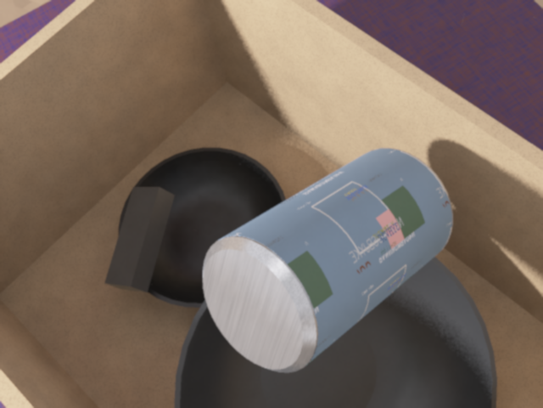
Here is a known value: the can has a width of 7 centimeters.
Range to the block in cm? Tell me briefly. 54 centimeters from the camera.
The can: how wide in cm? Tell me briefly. The stated value is 7 centimeters.
